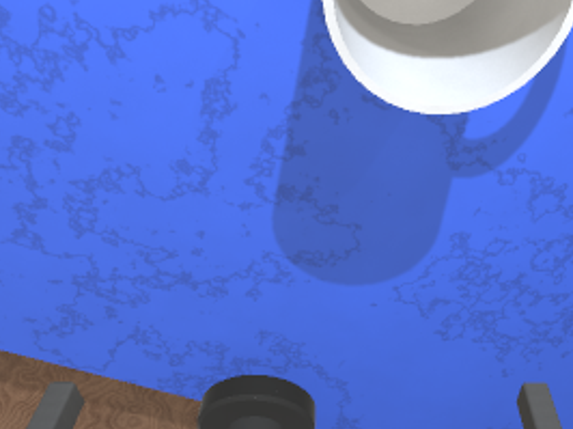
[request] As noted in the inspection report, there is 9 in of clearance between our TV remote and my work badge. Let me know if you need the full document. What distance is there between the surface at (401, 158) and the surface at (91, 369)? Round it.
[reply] Approximately 11 in.
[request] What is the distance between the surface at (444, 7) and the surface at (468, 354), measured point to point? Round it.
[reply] 10 in
